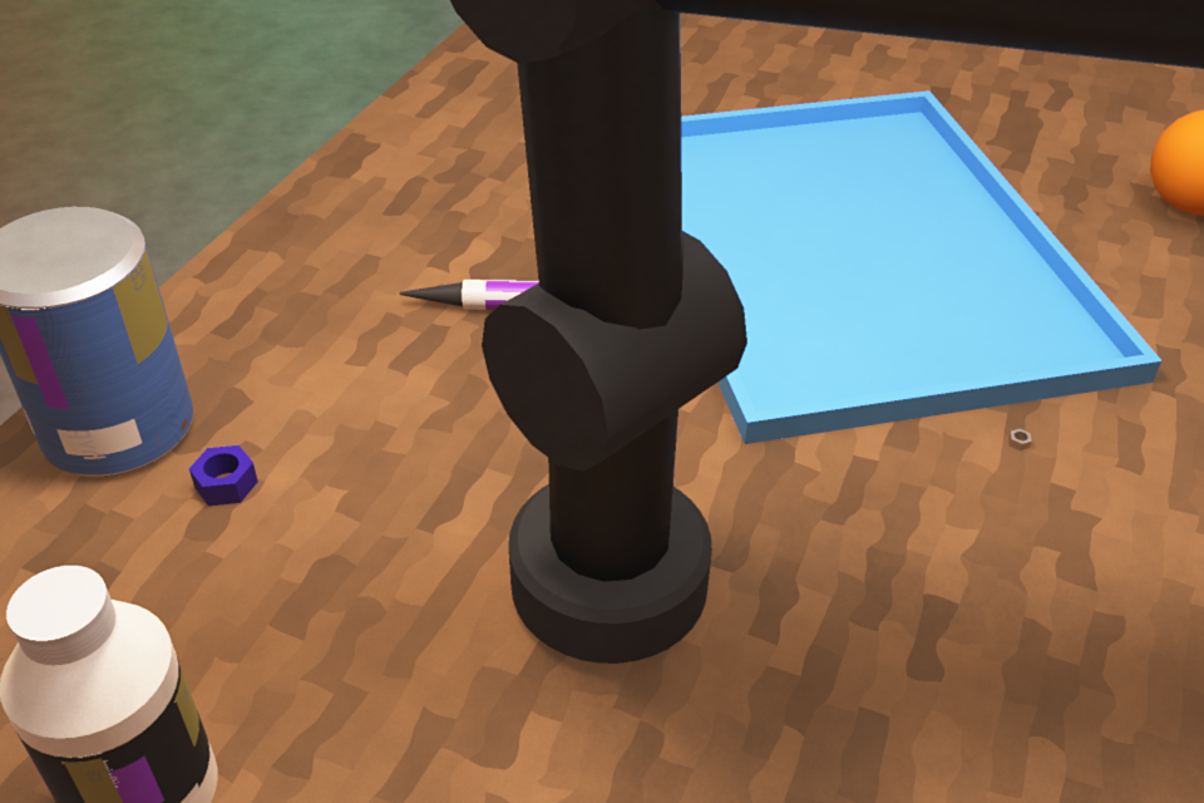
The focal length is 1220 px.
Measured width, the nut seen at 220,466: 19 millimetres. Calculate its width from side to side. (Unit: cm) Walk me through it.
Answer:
Real size ≈ 1.9 cm (as stated)
Answer: 1.9 cm
